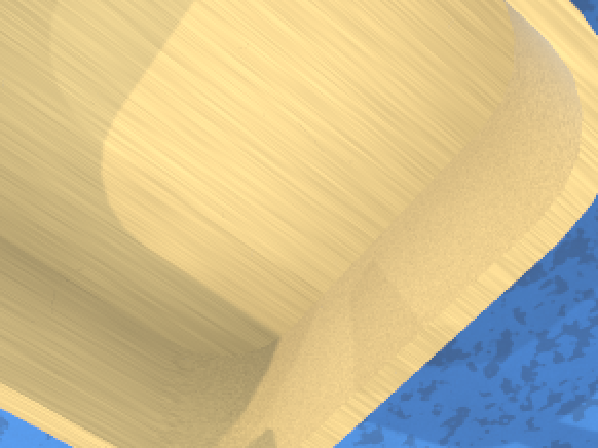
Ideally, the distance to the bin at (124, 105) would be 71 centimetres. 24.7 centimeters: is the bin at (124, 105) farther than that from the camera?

No.

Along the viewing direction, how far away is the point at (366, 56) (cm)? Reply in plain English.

Along the camera's viewing axis, the point at (366, 56) is 19.6 centimeters out.

